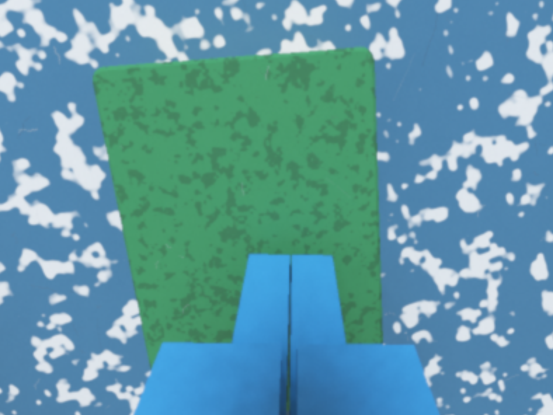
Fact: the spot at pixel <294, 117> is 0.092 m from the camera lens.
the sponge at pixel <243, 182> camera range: 0.098 m.
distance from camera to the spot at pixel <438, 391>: 0.15 m.
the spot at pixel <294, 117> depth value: 0.092 m.
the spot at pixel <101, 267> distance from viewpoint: 0.134 m.
